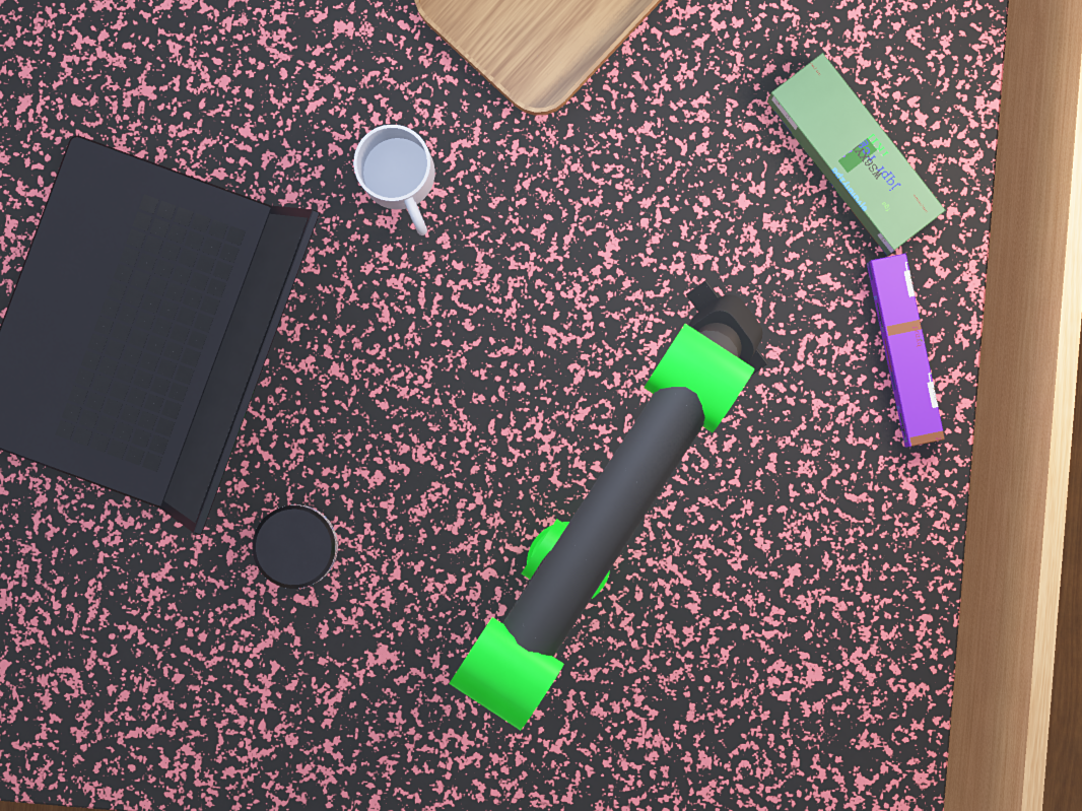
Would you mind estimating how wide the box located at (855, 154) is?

Width-wise, the box located at (855, 154) comes in at 0.07 metres.

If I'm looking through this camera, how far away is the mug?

The distance between the lens and the mug is 3 metres.

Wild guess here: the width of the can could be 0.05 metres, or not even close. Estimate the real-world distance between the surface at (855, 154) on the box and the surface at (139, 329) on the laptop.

The surface at (855, 154) on the box and the surface at (139, 329) on the laptop are 0.75 metres apart.

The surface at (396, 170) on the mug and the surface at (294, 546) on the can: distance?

Going straight from the surface at (396, 170) on the mug to the surface at (294, 546) on the can covers 0.4 metres.

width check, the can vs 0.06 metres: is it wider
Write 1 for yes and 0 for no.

1

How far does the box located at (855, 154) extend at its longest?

The true length of the box located at (855, 154), not its pixel size, is 0.2 metres.

